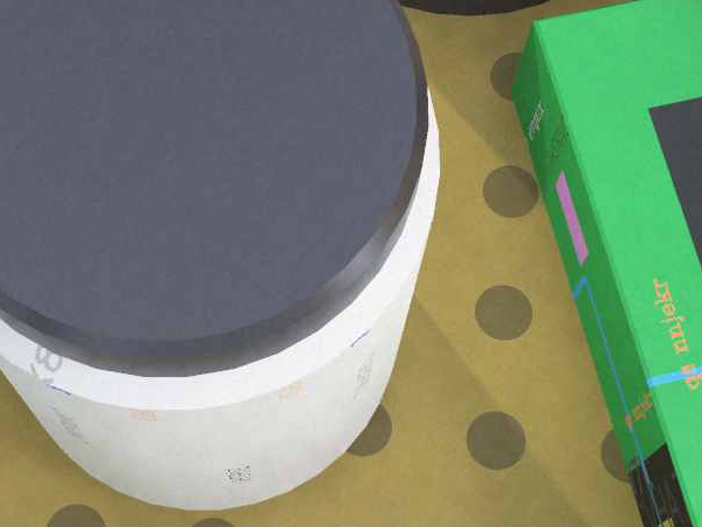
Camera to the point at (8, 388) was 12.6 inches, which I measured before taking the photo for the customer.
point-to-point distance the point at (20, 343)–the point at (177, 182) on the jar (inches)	1.4
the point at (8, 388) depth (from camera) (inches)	12.6
